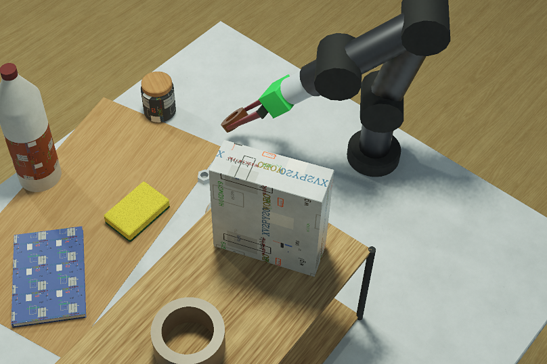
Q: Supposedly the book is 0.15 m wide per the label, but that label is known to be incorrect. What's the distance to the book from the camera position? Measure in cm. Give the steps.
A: Actual size ≈ 13.3 cm
Edges: (12, 277), (83, 275)
Size in pixels = √((83 − 12)² + (277 − 275)²) = 71 px
Focal length ≈ 850 px
Depth = focal length × actual size ÷ size in pixels = 850 × 13.3 ÷ 71 = 159.2 cm
